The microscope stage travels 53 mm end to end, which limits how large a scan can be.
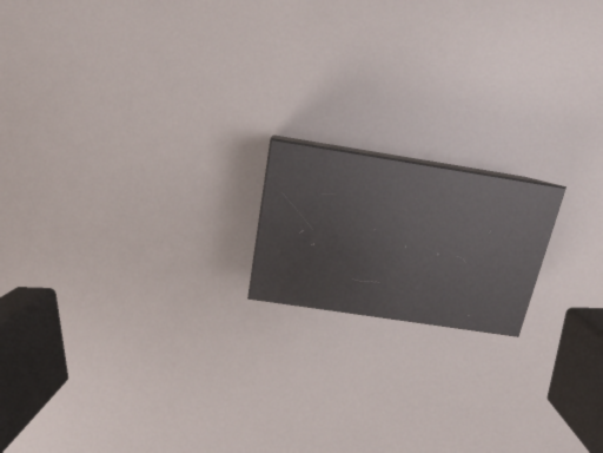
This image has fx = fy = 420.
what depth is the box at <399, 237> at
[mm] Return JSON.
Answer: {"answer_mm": 153}
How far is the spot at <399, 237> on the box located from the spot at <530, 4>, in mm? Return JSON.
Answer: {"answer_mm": 104}
